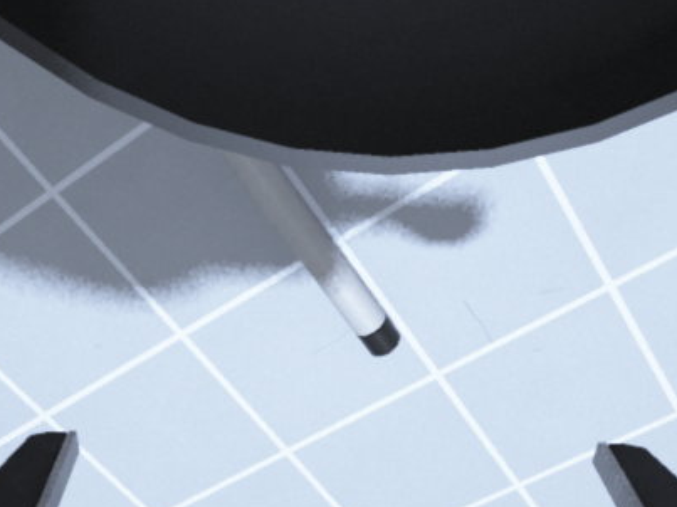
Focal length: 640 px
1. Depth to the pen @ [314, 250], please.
169mm.
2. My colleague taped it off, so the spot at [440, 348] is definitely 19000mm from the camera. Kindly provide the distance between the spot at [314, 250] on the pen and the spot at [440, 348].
56mm.
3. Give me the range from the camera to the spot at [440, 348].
It looks closer to 200mm, so I'd double-check that 19000mm.
